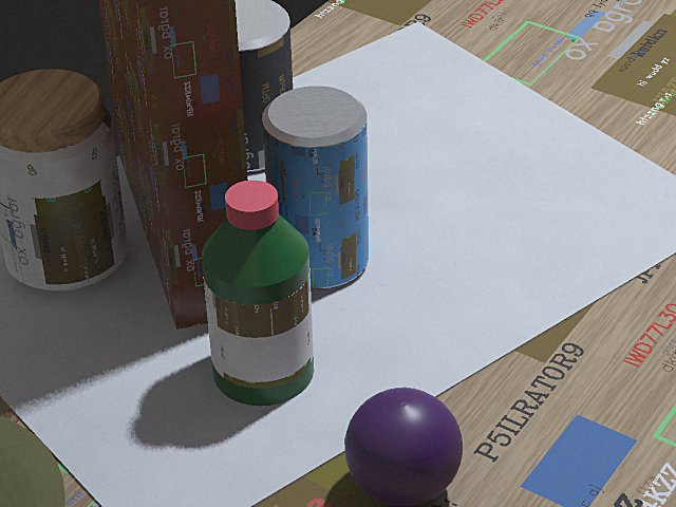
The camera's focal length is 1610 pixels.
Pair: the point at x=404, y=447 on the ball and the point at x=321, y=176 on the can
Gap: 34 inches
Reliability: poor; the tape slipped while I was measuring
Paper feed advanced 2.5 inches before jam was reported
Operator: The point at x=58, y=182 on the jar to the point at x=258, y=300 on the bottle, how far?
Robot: 6.6 inches.
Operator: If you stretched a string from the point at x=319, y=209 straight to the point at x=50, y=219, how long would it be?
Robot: 6.7 inches.
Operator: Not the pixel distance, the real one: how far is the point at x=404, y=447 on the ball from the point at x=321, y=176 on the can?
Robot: 8.1 inches.
